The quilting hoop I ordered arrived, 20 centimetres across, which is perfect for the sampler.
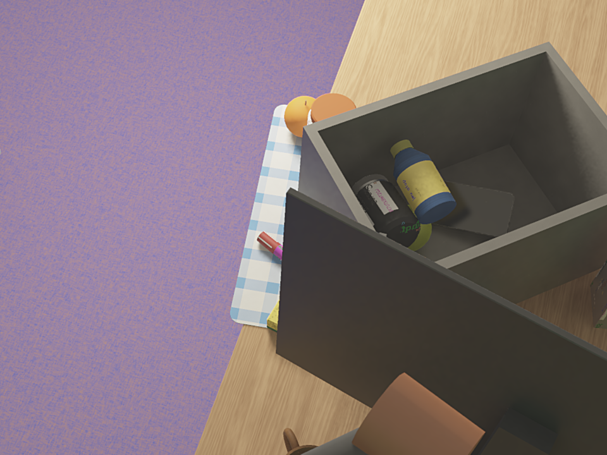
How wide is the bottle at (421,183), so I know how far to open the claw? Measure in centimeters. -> 5 centimetres or so.
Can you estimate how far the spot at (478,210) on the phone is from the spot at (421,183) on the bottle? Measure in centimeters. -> I get 16 centimetres.
